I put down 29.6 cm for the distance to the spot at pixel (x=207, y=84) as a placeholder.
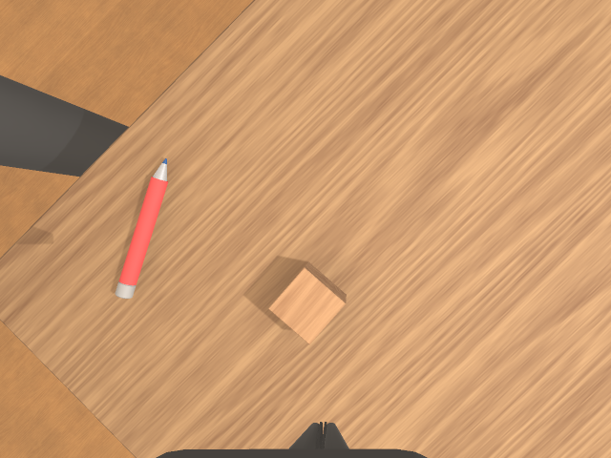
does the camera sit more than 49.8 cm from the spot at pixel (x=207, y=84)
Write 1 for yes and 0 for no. 0
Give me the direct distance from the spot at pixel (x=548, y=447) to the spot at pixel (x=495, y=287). 15 cm
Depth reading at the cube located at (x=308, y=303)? 36.6 cm
